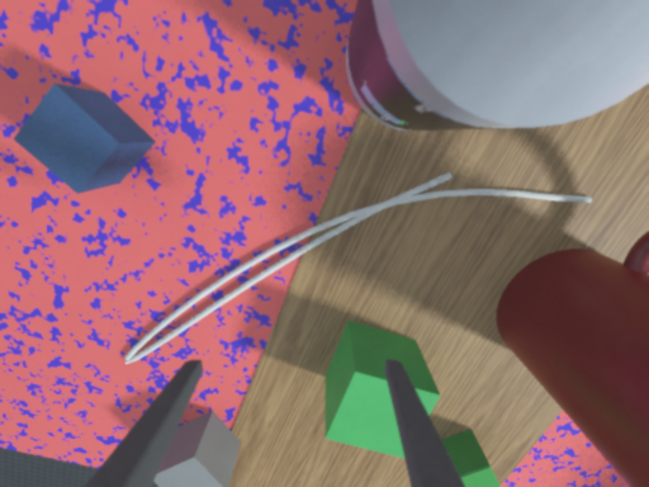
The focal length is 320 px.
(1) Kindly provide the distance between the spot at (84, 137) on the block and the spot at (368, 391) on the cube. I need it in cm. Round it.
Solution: Roughly 18 cm.
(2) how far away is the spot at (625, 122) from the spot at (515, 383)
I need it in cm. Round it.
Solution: Roughly 17 cm.
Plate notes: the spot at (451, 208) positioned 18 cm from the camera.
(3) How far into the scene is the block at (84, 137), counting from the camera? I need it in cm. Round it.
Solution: Roughly 14 cm.
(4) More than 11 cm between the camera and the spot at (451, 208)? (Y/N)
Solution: Y.
